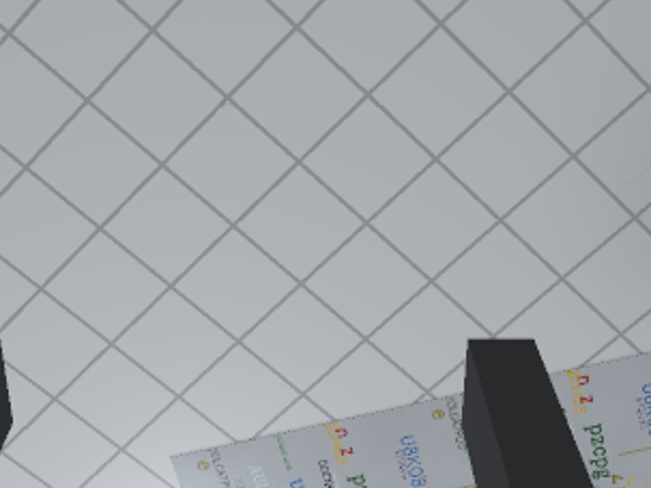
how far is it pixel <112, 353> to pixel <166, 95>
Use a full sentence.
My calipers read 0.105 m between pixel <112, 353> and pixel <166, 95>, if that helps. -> The distance from pixel <112, 353> to pixel <166, 95> is 0.105 m.
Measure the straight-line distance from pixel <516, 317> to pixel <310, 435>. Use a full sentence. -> The distance from pixel <516, 317> to pixel <310, 435> is 0.093 m.
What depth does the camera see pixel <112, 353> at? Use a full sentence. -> The depth at pixel <112, 353> is 0.349 m.
